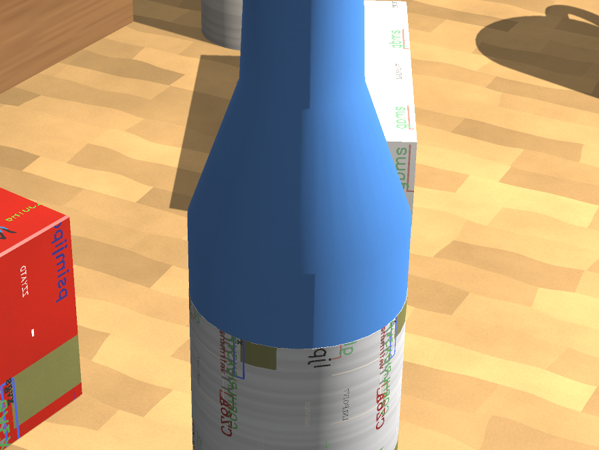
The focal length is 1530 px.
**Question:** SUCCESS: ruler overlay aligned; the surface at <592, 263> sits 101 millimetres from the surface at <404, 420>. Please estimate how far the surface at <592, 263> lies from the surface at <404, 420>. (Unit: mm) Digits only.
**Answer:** 101

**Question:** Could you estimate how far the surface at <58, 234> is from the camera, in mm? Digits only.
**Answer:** 380

